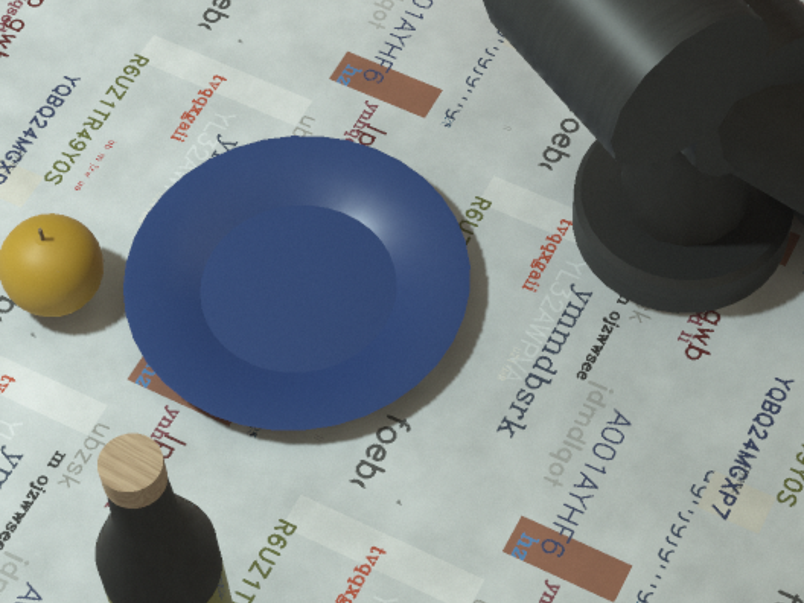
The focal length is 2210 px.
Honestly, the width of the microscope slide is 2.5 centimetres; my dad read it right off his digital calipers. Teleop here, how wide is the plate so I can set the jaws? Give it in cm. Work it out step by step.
Distance from the camera ~ 130.9 cm
Edge pixels: (124, 283), (469, 283)
Apparent size = 469 - 124 = 345 px
Real size = distance from the camera * apparent size / focal length = 130.9 * 345 / 2210 = 20.4 cm
